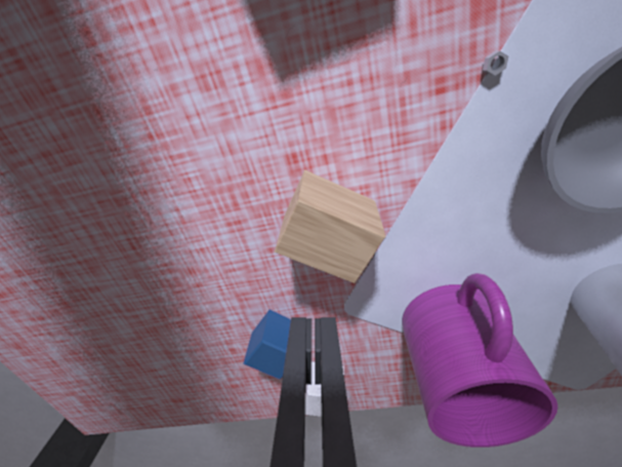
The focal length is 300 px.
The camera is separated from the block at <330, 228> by 16.2 cm.
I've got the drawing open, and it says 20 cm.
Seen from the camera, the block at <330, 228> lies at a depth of 20 cm.
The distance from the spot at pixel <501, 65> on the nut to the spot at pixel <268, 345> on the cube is 28.2 cm.
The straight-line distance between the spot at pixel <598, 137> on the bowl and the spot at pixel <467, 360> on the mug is 18.2 cm.
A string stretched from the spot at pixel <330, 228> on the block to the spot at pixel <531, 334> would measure 27 cm.
